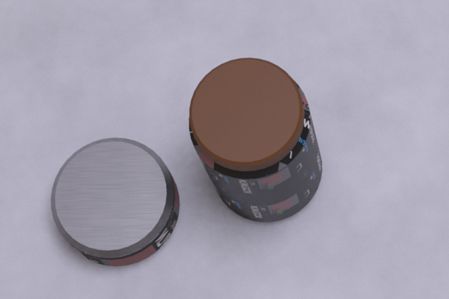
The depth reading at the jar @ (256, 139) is 0.898 metres.
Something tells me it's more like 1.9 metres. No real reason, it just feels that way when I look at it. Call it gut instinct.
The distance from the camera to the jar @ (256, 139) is 0.898 metres.
